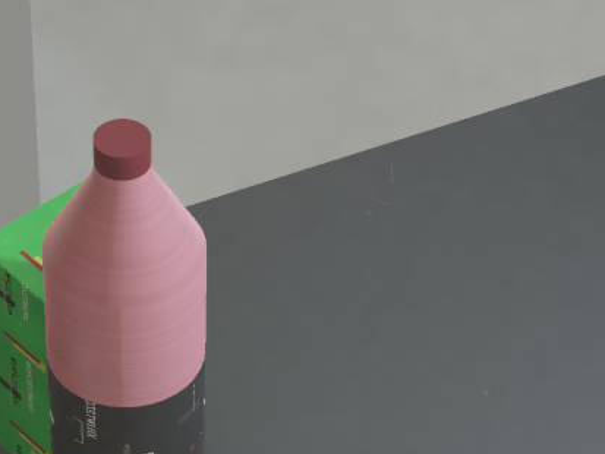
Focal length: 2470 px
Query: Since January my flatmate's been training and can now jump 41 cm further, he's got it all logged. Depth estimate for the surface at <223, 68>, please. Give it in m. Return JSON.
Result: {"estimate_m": 3.24}
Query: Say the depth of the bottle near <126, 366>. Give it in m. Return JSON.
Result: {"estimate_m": 1.31}
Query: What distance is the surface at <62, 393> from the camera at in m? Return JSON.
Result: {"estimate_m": 1.35}
